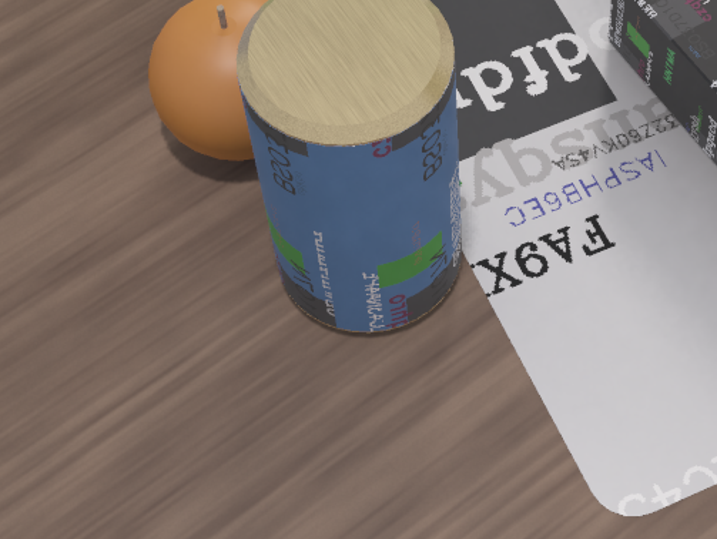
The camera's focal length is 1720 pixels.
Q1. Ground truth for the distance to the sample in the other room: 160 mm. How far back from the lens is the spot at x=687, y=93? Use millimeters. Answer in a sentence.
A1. I'd say 622 mm.

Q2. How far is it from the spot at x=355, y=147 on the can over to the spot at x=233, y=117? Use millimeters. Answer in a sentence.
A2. I get 112 mm.

